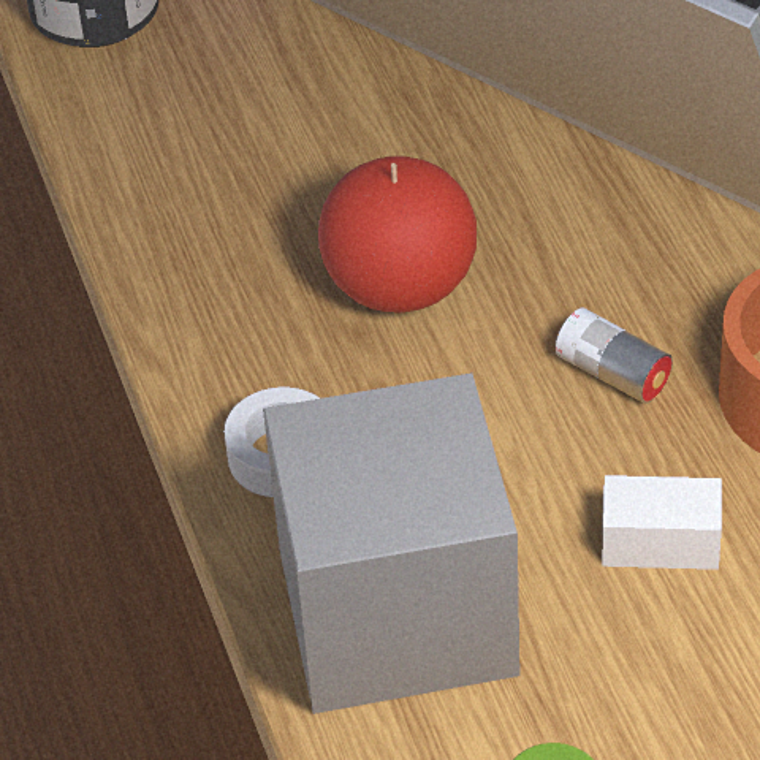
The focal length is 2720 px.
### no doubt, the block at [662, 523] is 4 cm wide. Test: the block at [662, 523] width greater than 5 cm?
No

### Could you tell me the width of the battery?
~2 cm

